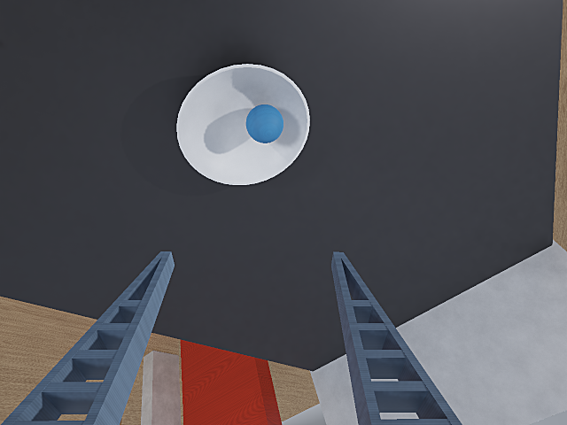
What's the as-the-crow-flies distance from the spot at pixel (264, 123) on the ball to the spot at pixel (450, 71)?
0.261 metres

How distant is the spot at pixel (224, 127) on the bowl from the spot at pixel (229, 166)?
0.049 metres

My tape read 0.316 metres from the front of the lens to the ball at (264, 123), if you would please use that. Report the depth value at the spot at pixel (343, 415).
0.928 metres

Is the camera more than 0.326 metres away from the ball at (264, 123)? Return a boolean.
false

